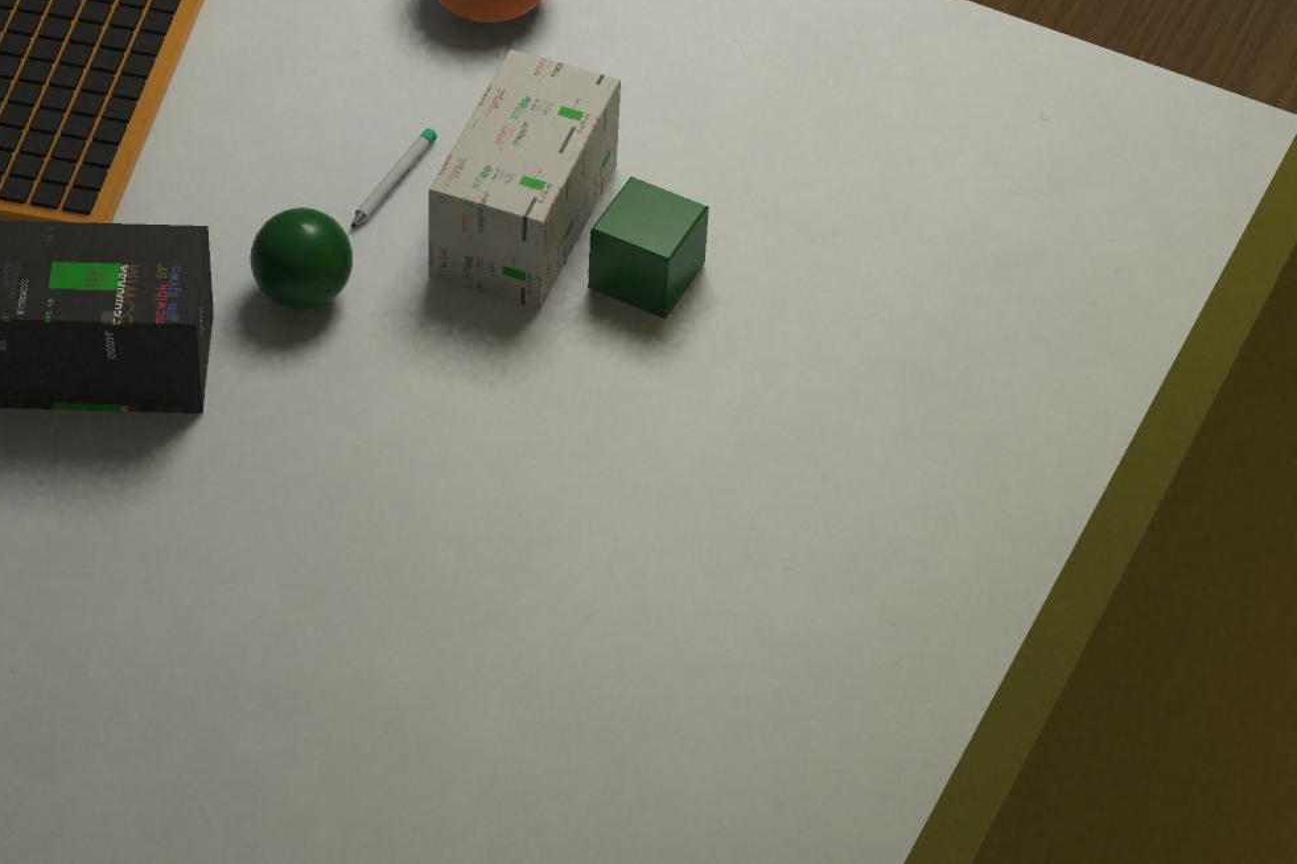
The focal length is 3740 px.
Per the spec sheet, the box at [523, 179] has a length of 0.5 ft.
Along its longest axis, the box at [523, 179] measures 0.5 ft.
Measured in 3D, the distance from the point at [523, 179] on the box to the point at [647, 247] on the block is 0.3 ft.
